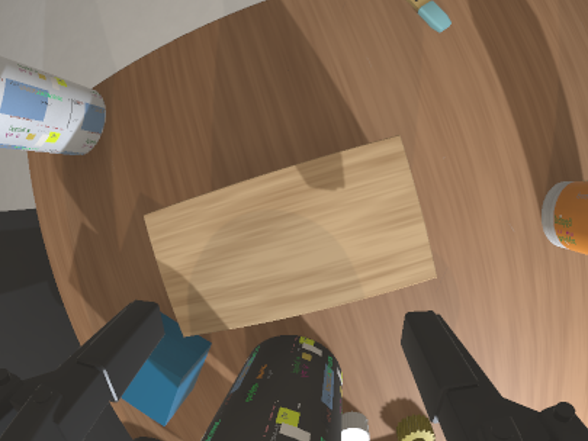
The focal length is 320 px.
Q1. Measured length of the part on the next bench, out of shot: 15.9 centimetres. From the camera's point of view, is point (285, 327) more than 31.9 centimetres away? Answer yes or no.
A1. no

